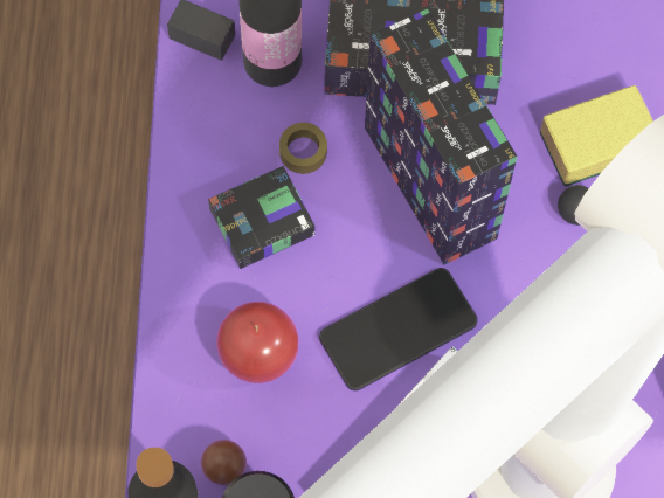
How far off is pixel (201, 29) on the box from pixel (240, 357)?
0.36 m
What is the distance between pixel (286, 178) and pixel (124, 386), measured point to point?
0.98 m
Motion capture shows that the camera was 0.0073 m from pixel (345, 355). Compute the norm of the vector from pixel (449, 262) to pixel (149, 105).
1.17 m
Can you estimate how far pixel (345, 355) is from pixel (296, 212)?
0.15 m
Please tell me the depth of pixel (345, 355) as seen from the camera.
0.0073 m can't be right. It looks like about 1.86 m.
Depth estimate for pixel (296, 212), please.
1.89 m
